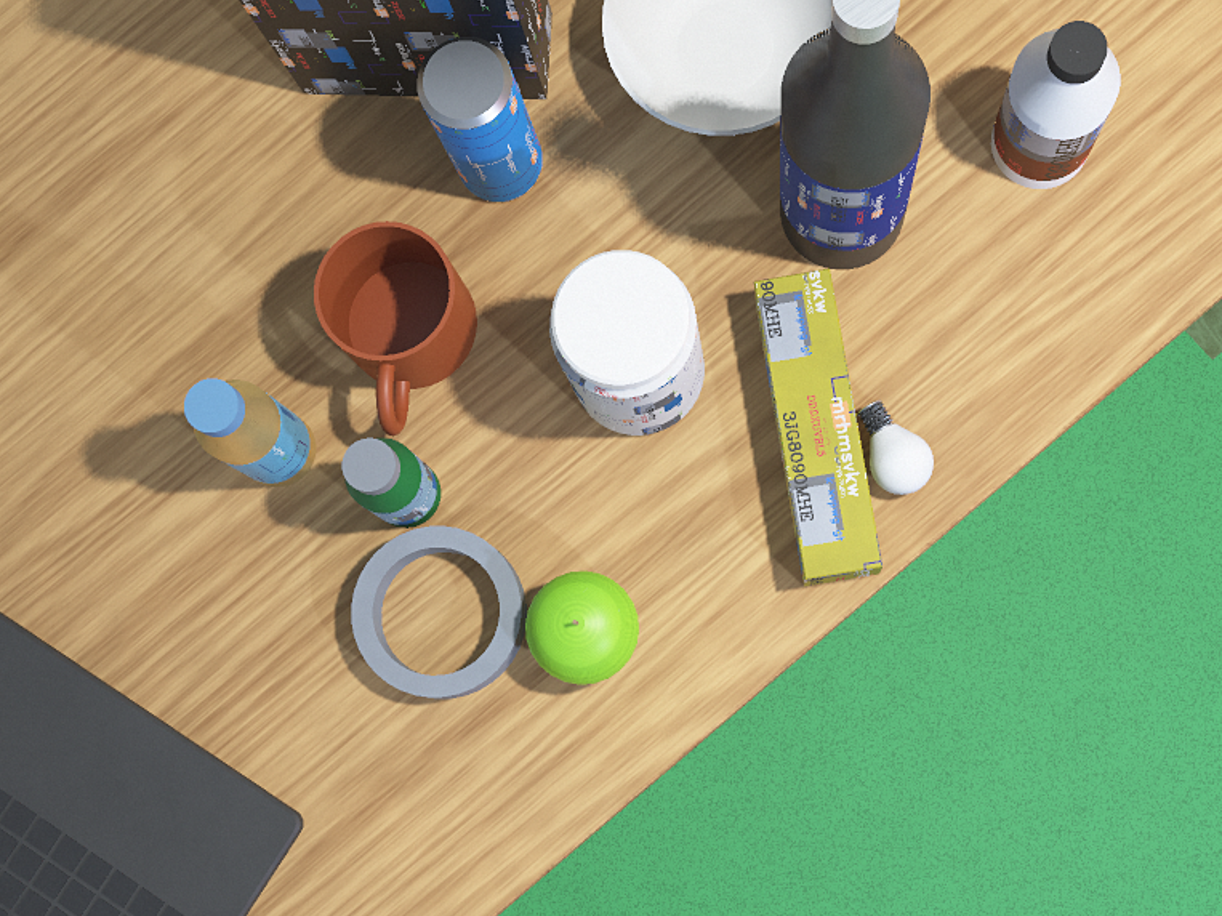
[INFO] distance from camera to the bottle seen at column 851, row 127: 0.88 m.
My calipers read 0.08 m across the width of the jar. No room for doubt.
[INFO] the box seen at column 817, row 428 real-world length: 0.19 m.
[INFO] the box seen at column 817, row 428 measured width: 0.05 m.
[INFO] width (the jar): 0.08 m.
